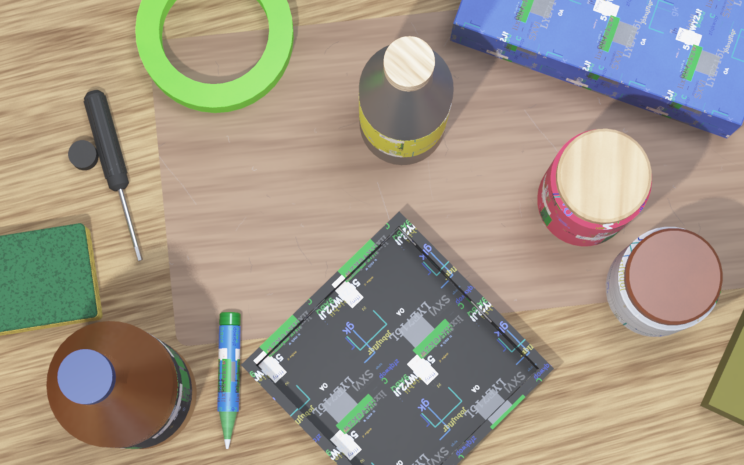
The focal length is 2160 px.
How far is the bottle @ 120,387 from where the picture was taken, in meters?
1.23 m

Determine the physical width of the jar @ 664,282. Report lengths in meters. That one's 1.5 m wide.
That 1.5 m doesn't fit this picture. I'd estimate 0.07 m.

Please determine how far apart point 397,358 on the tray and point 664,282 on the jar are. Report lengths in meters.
0.2 m

